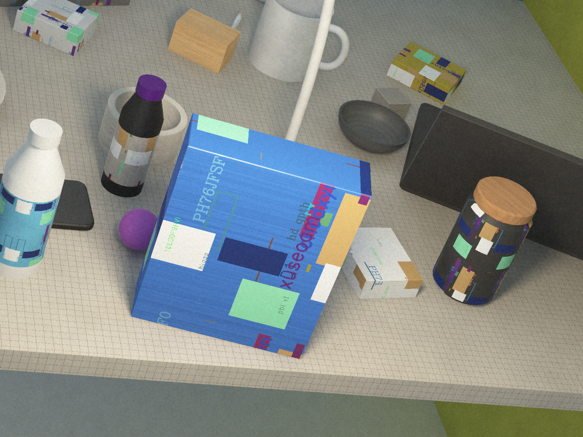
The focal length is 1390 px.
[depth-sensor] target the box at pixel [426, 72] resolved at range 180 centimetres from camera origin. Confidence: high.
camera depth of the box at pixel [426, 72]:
180 centimetres
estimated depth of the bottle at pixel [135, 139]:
139 centimetres
